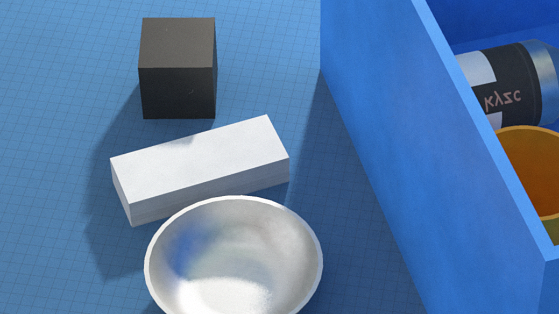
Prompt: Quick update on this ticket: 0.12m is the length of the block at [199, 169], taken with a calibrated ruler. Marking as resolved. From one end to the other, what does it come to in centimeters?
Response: 12 cm

